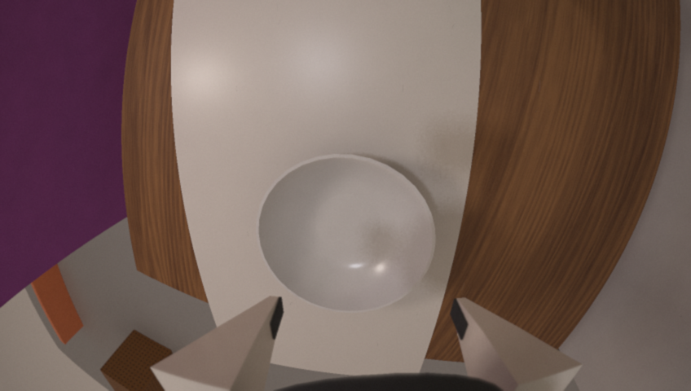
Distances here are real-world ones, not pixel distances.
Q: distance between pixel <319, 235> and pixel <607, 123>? 378 mm.
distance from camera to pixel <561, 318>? 330 mm.
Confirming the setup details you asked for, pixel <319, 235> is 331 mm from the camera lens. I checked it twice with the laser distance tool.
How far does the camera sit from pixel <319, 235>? 331 mm.
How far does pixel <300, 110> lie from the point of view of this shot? 287 mm.
